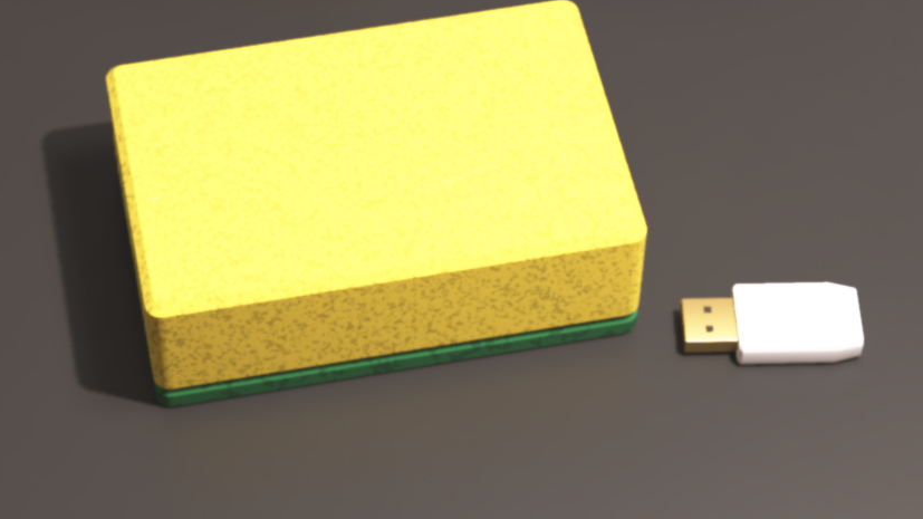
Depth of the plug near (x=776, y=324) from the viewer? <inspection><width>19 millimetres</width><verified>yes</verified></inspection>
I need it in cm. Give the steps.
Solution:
Actual size = 1.9 cm (from the question)
Opposite edges: (770, 285), (771, 363)
Size in pixels = √((771 − 770)² + (363 − 285)²) = 78 px
Focal length ≈ 2840 px
Depth = focal length × actual size / size in pixels = 2840 × 1.9 / 78 = 69.2 cm
